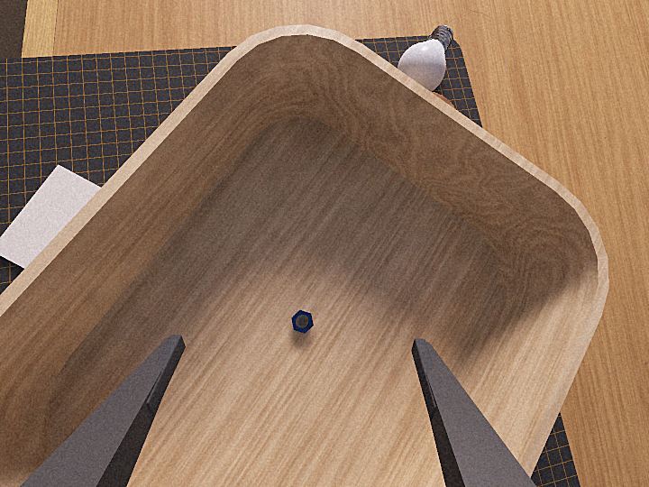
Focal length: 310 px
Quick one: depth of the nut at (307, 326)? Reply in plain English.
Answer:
I'd estimate 0.19 m.
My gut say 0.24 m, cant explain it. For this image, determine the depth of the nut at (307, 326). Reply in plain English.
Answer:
I'd say 0.19 m.
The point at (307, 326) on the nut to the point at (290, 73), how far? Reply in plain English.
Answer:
roughly 0.15 m
